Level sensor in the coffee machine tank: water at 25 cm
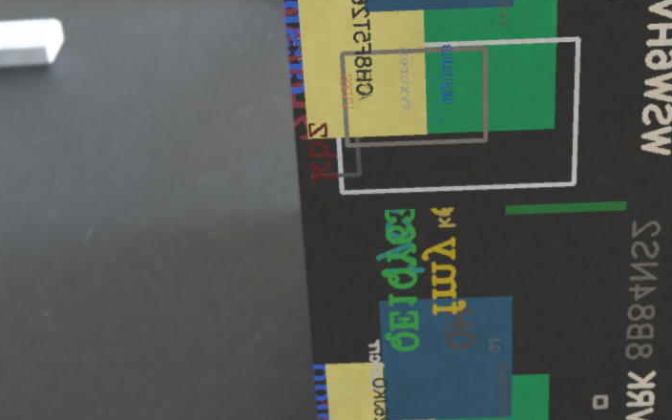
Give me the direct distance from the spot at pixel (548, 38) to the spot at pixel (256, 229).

A string stretched from the spot at pixel (548, 38) to the spot at pixel (256, 229) would measure 25.9 cm.

